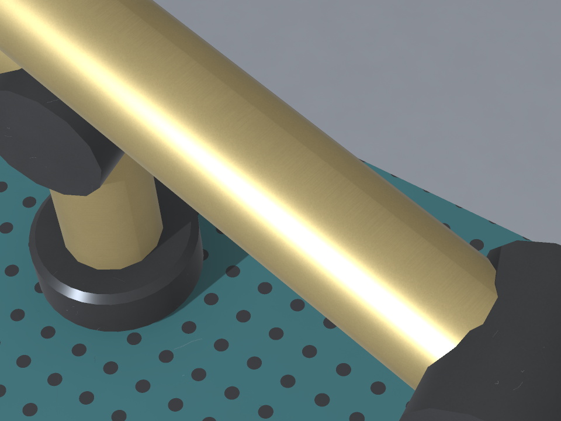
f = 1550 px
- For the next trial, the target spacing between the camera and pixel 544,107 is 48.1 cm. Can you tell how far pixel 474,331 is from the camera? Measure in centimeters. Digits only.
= 54
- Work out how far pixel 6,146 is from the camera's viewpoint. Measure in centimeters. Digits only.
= 74.3
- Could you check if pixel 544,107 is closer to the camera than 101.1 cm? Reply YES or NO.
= NO
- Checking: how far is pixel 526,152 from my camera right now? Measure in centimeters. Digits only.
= 179.3
